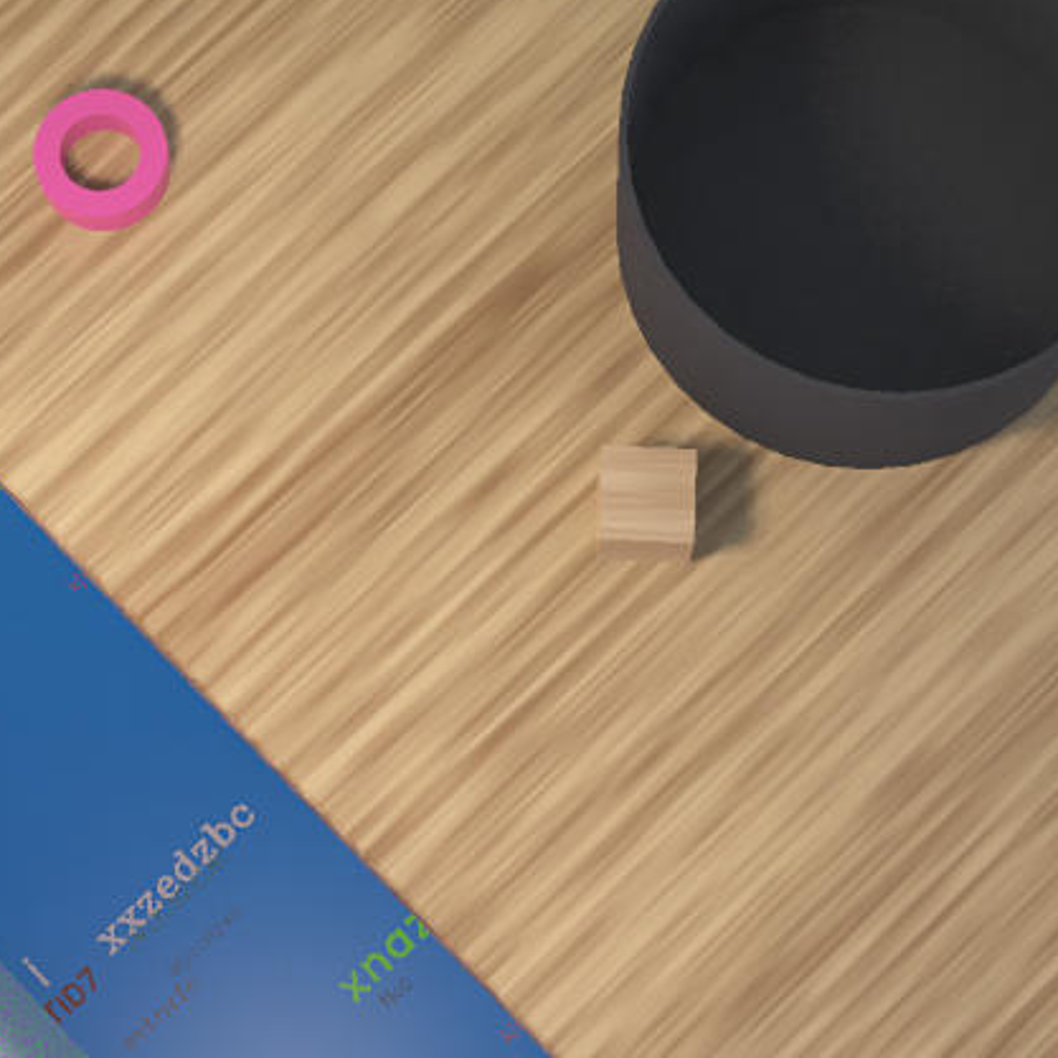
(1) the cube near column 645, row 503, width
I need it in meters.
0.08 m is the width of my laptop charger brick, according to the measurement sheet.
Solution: 0.04 m
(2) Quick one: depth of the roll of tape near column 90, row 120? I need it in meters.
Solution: 1.43 m
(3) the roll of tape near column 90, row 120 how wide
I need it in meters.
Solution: 0.05 m
